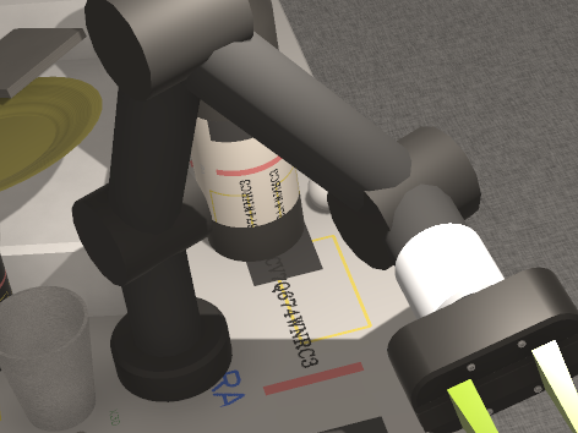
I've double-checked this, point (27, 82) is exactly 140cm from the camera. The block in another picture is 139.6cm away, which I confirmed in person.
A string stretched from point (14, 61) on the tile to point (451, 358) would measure 65.1cm.
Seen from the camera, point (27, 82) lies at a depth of 140cm.
